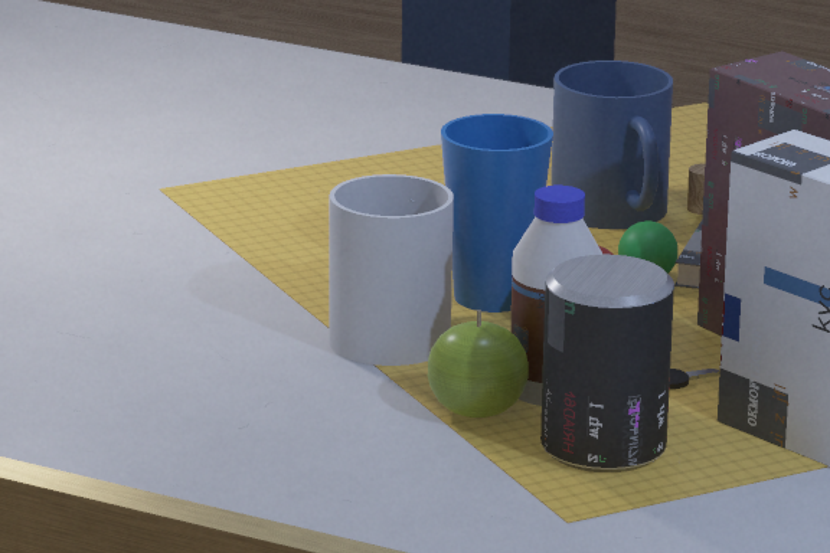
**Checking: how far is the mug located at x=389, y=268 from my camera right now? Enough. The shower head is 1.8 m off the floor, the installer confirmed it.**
Around 2.07 m.

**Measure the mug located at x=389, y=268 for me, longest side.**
Probably 0.12 m.

